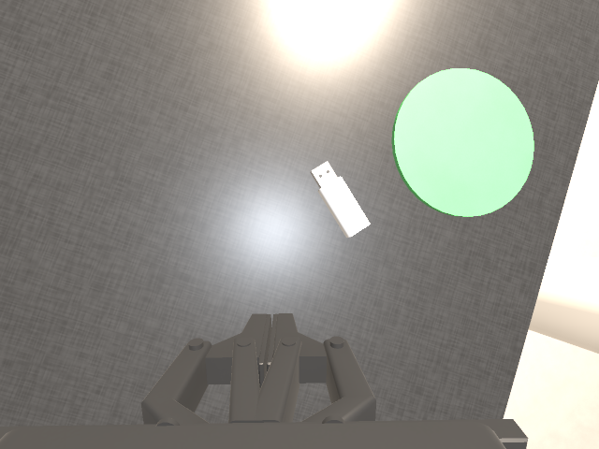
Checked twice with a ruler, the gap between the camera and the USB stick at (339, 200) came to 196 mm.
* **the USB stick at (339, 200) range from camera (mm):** 196
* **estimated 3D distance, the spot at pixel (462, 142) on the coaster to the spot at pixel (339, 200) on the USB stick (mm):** 93
